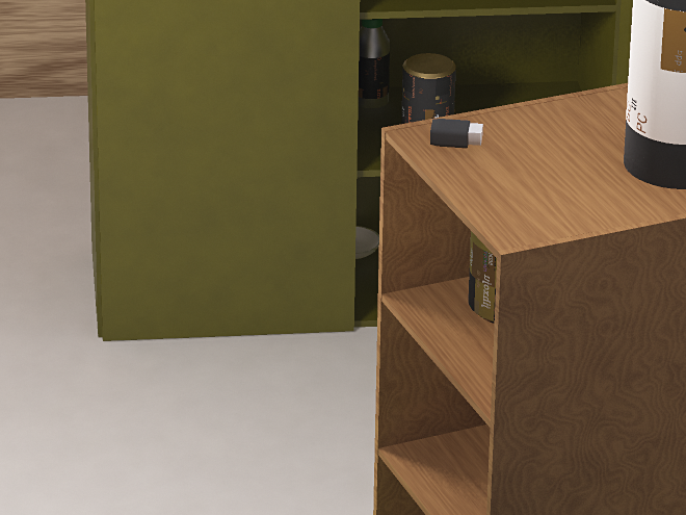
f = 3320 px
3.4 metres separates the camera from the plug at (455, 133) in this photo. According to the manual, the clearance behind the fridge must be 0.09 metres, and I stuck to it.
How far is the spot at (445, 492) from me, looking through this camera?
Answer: The camera is 3.56 metres from the spot at (445, 492).
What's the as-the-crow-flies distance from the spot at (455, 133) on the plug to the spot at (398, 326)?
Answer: 0.27 metres
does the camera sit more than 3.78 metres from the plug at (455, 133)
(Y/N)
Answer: N
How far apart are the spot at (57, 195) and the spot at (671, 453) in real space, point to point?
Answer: 3.1 metres
